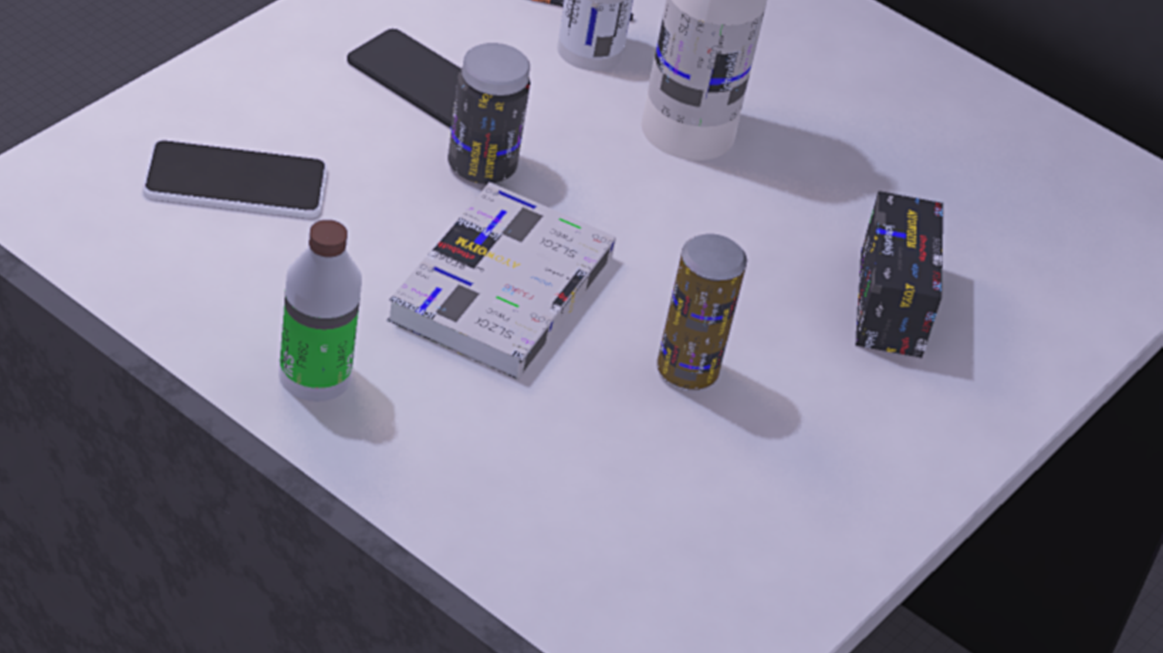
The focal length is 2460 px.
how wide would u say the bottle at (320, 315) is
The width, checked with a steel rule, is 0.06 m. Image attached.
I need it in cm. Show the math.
Real size = 6.0 cm (your figure)
Answer: 6.0 cm
